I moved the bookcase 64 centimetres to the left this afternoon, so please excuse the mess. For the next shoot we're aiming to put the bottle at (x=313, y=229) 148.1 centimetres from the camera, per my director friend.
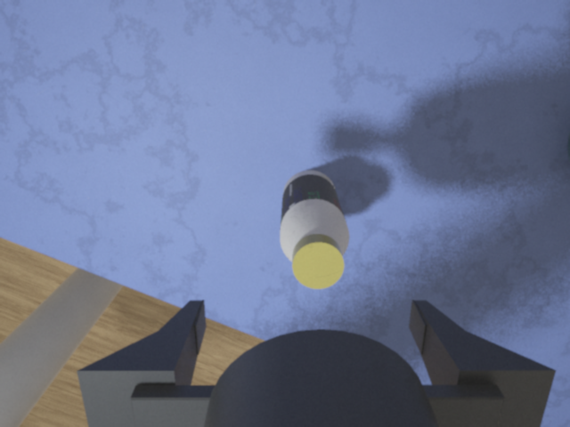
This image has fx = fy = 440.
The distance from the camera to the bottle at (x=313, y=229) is 26.9 centimetres.
